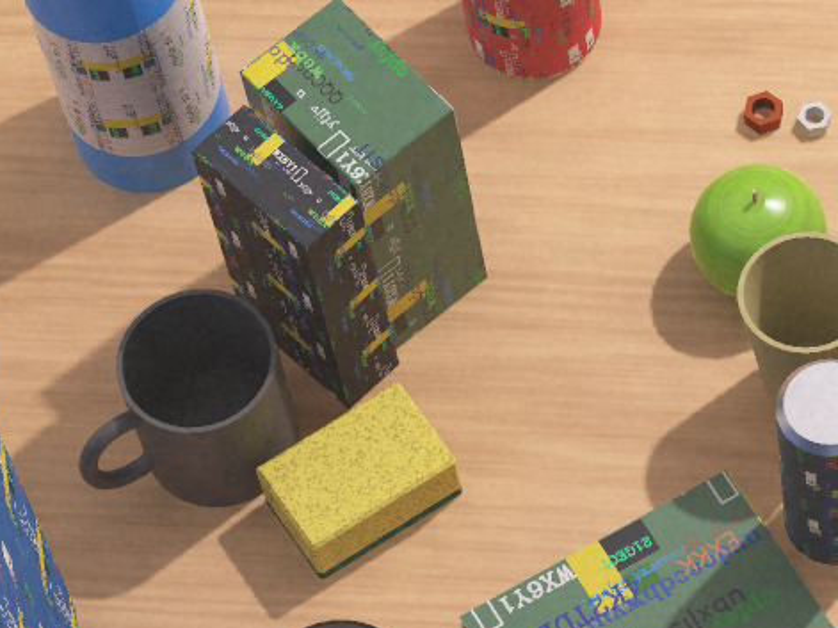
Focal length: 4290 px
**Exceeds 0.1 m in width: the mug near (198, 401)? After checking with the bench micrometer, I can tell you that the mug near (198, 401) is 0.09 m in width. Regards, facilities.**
Nope.

